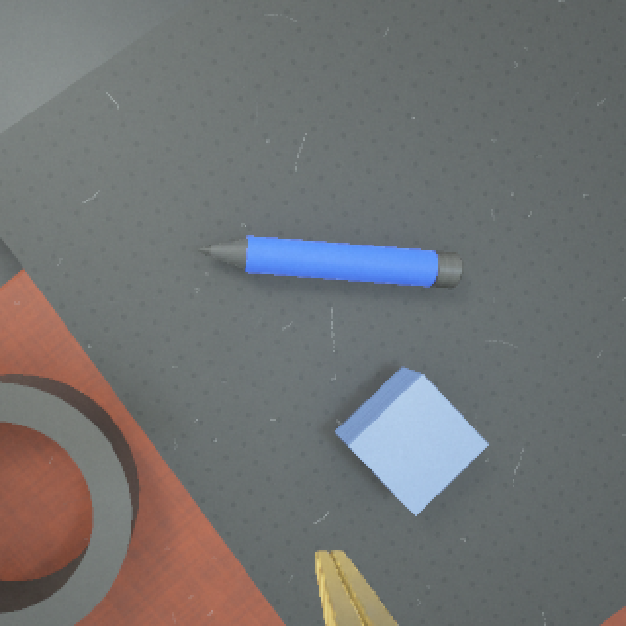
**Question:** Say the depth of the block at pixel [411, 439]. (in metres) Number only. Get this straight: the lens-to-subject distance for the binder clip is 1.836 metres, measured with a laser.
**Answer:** 0.224

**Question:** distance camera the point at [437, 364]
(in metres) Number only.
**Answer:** 0.25

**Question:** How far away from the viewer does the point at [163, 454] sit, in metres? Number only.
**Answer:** 0.225

